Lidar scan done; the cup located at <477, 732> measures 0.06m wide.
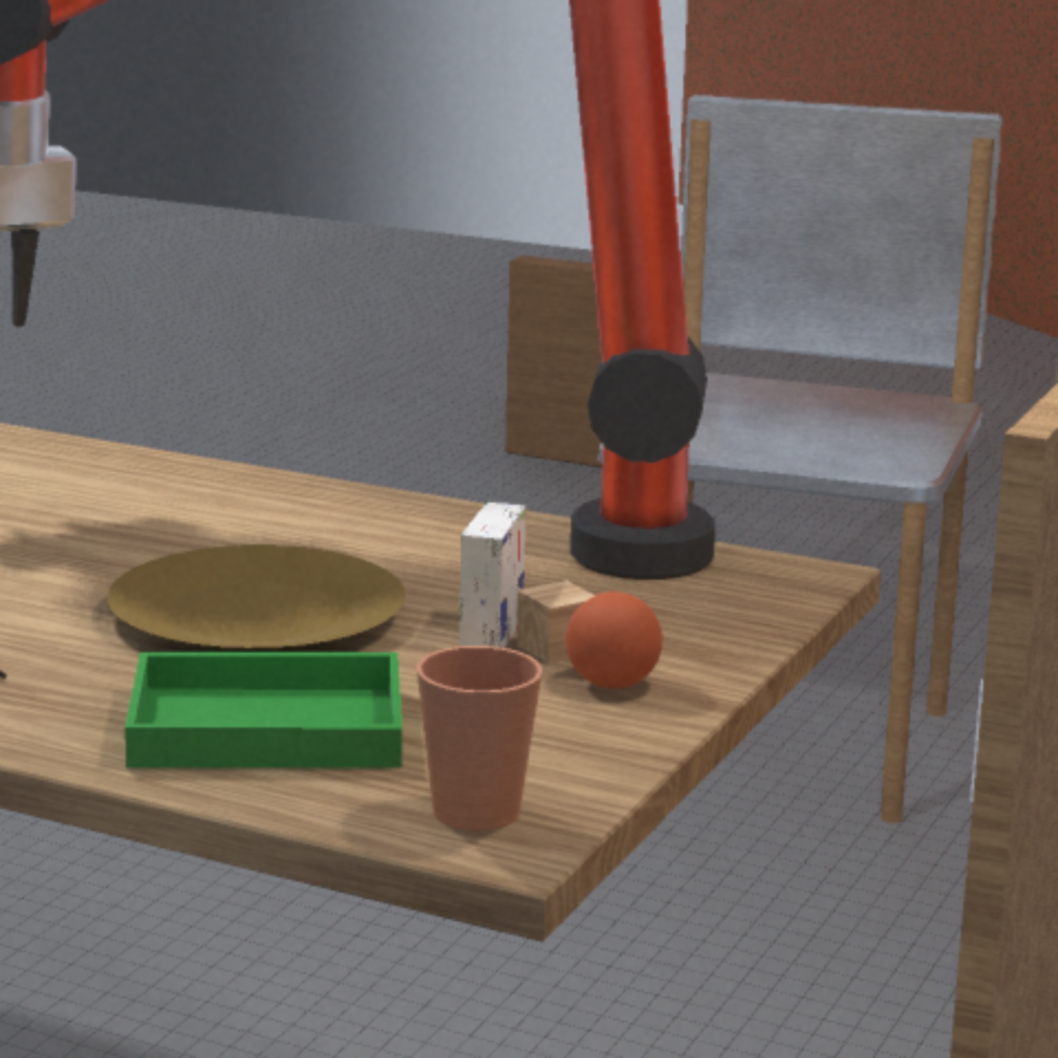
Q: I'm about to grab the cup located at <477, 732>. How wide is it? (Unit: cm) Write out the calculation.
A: True size = 6.0 cm, as given
No estimate is needed, so the answer is 6.0 cm.
